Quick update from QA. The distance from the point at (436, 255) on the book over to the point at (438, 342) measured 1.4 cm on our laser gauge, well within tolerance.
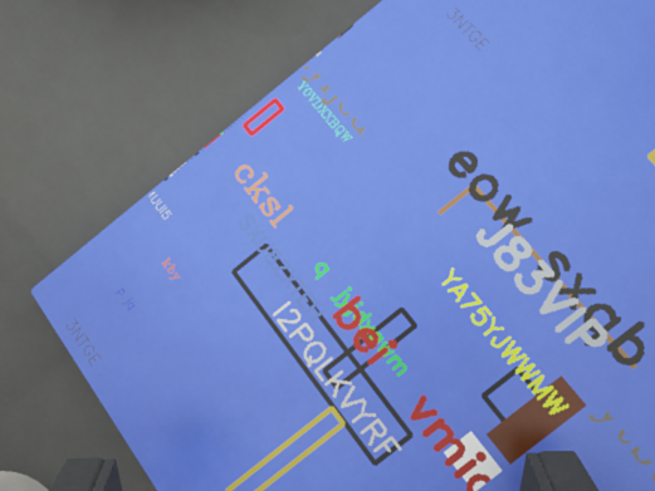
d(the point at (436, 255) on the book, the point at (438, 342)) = 1.4 cm.
